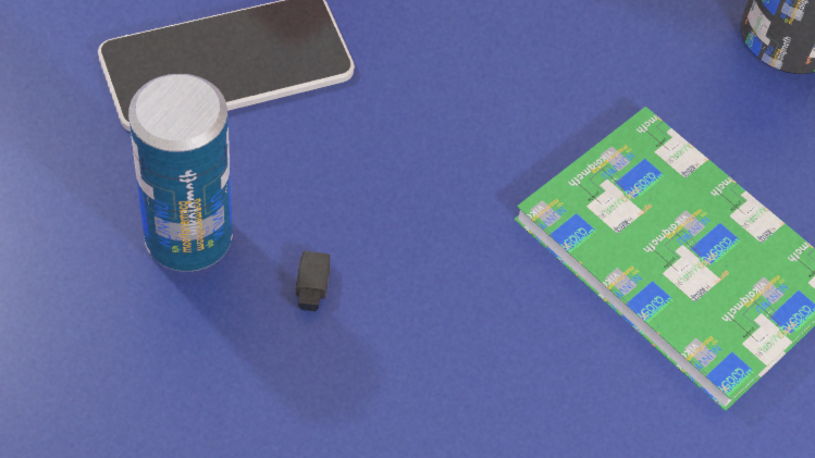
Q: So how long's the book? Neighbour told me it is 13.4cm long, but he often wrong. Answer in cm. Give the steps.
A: Distance ~ 98.6 cm
Endpoints: (581, 157), (791, 347)
Apparent size = sqrt((791 - 581)**2 + (347 - 157)**2) = 283 px
Focal length ~ 1560 px
Real size = distance * apparent size / focal length = 98.6 * 283 / 1560 = 17.9 cm
